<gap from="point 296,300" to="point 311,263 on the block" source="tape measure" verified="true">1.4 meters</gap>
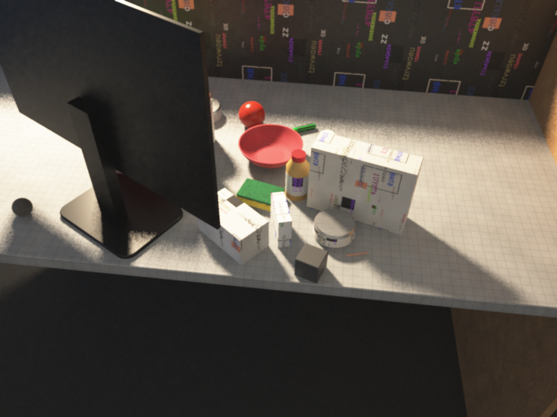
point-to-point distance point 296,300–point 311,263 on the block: 1.4 meters
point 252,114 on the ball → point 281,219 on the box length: 0.484 meters
